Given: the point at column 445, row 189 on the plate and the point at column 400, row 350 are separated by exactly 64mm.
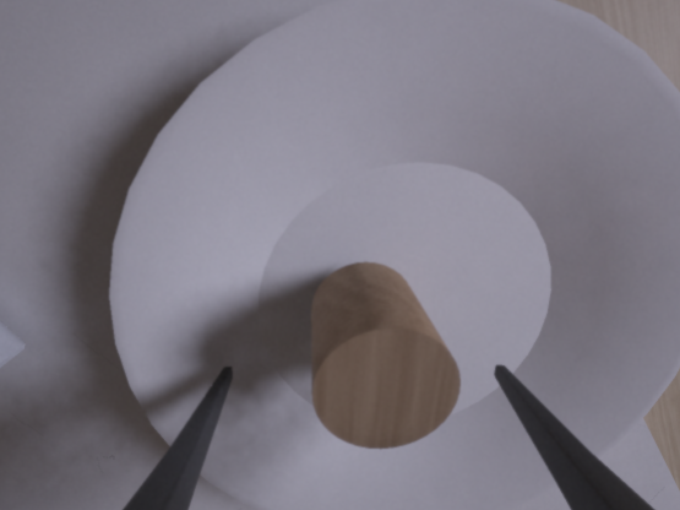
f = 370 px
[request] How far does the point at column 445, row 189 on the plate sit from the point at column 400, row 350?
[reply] Straight line: 64mm.
